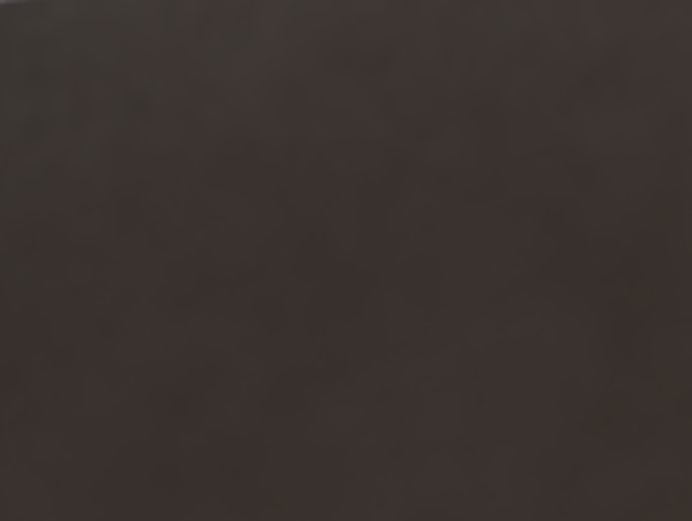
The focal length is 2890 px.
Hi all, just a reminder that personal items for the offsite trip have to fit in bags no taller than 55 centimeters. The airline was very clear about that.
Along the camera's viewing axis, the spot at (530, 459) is 67.5 centimeters out.
